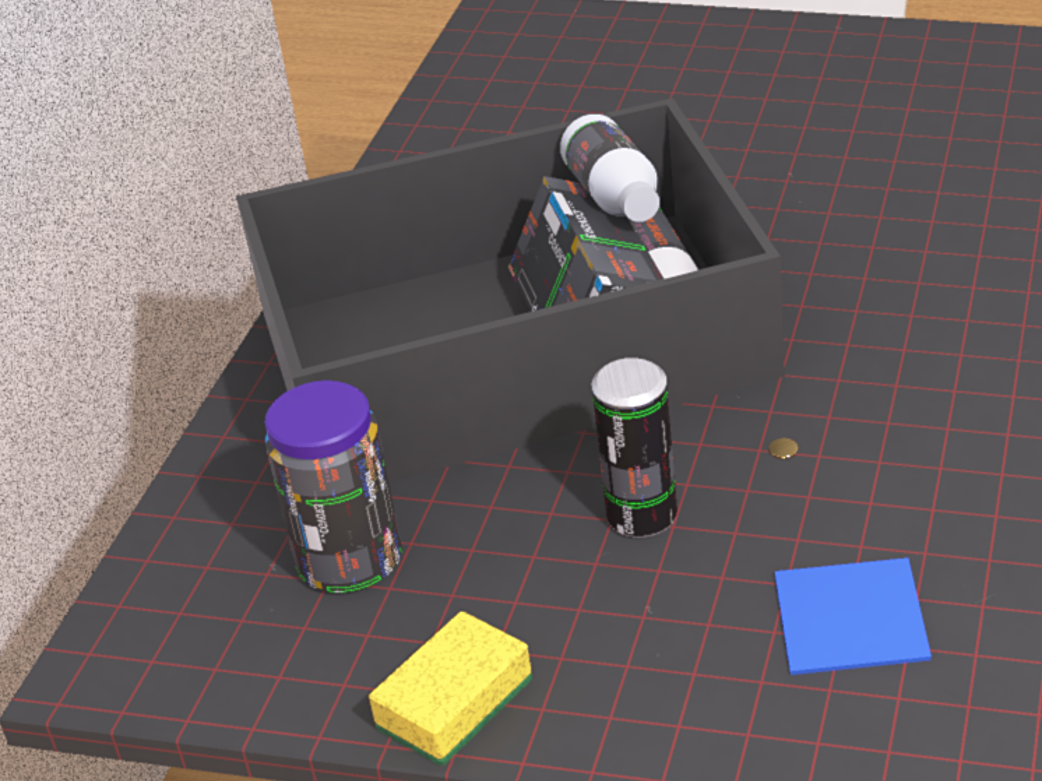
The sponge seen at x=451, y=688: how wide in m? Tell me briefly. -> That'd be about 0.07 m.
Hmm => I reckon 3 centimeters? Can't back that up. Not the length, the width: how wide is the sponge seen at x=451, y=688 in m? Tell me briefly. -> 0.07 m wide.
